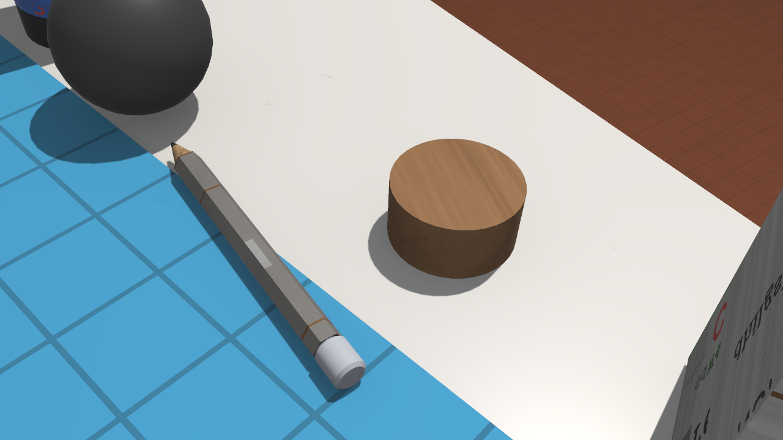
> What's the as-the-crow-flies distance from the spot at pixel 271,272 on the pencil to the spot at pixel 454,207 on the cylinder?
About 0.058 m.
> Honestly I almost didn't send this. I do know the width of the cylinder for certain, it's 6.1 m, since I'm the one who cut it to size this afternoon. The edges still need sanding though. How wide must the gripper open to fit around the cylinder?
About 0.041 m, going by the photo. Is 6.1 m a typo?
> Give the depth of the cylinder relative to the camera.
About 0.221 m.
